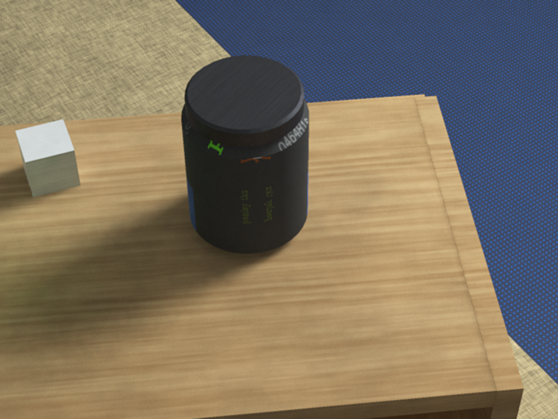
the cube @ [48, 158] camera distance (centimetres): 84
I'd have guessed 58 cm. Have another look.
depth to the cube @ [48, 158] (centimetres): 84
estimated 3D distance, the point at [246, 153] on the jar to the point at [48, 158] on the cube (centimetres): 17
